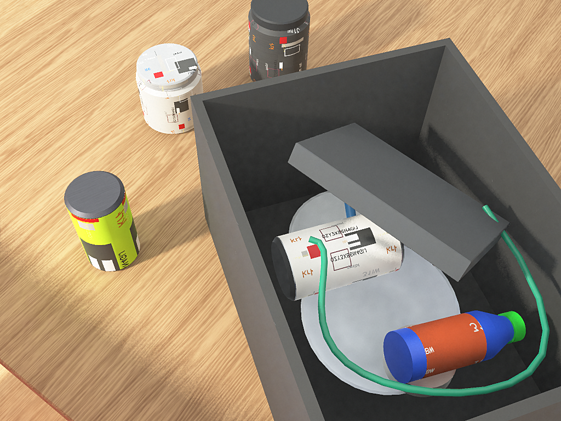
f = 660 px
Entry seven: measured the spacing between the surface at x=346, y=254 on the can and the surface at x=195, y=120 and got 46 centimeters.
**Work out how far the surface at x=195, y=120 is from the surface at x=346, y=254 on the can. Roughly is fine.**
46 centimeters

